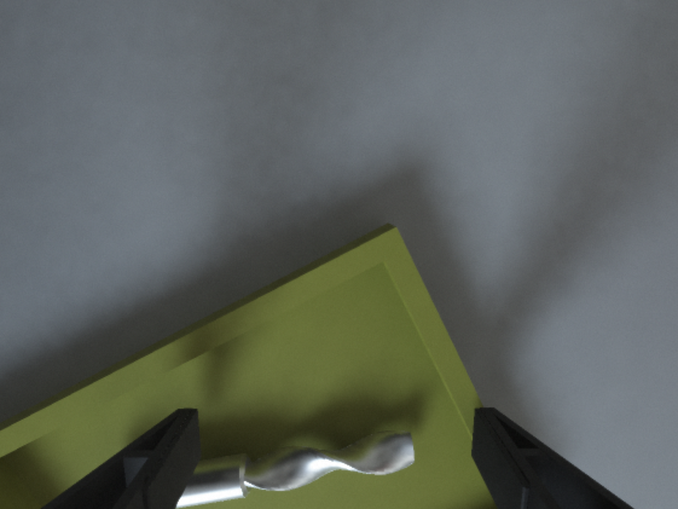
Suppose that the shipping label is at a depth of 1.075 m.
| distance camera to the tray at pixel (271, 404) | 0.111 m |
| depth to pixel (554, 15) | 0.101 m |
